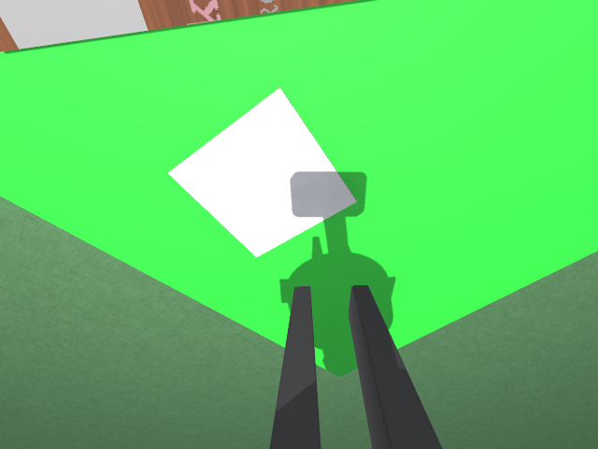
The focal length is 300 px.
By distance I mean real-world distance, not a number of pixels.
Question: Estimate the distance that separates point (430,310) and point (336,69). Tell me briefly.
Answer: I'd say 230 mm.

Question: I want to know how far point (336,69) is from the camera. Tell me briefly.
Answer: Point (336,69) sits about 163 mm away.

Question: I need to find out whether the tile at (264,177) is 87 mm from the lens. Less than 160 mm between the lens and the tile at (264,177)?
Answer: No

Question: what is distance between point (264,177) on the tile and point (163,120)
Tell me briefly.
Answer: It's about 67 mm.

